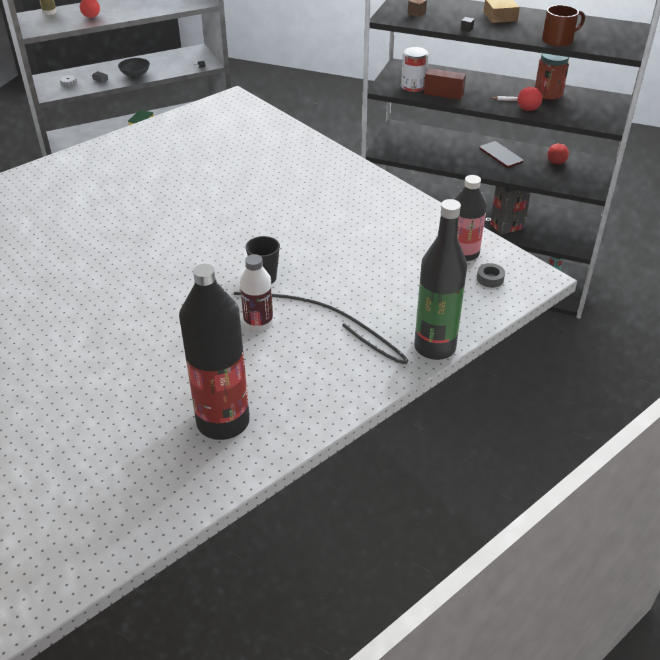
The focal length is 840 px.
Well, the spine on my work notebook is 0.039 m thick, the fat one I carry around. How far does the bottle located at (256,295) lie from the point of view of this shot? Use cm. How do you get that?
Real size: about 5.3 cm
Endpoints: (241, 294), (270, 291)
Apparent size = sqrt((270 - 241)^2 + (294 - 291)^2) = 29 px
Depth = focal length * real size / apparent size = 840 * 5.3 / 29 = 153.5 cm
